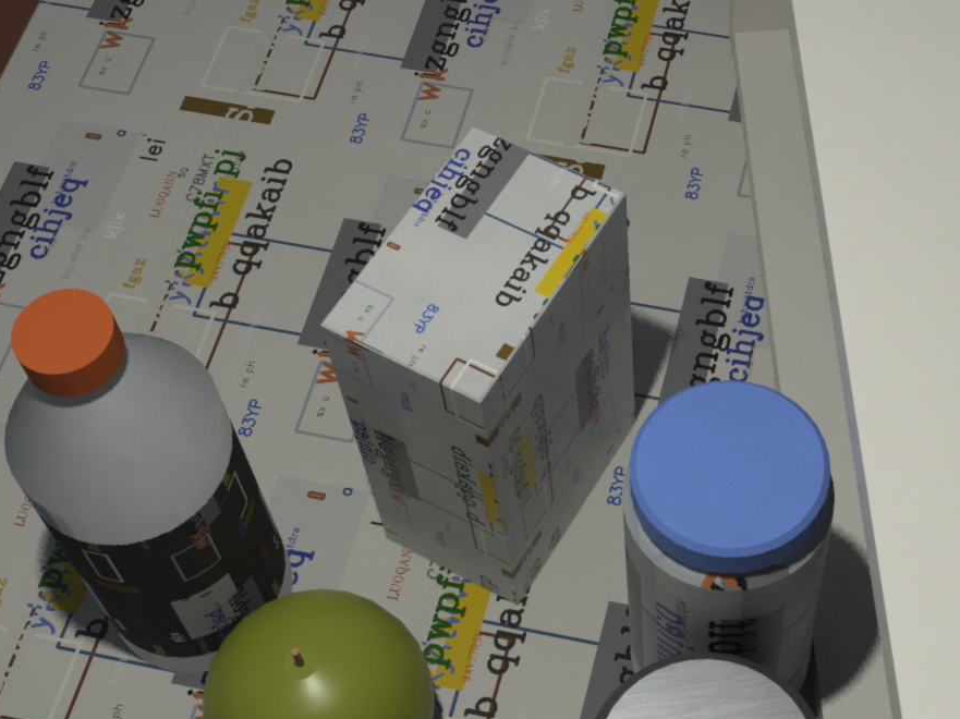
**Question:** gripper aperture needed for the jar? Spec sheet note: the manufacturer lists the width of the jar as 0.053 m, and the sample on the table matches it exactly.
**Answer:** 0.053 m

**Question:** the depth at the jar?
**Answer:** 0.449 m

